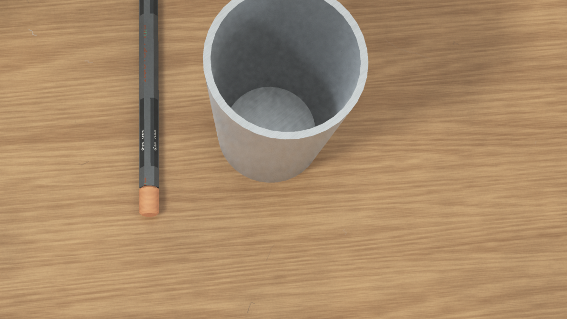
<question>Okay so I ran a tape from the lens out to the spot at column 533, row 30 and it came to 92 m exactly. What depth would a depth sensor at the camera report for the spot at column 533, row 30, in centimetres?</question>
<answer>I think there's been a mix-up: it looks like 92.3 cm, not 92 m.</answer>
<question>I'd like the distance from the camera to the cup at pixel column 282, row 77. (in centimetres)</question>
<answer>89.2 cm.</answer>
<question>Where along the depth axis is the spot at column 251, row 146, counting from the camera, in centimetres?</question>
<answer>82.6 cm.</answer>
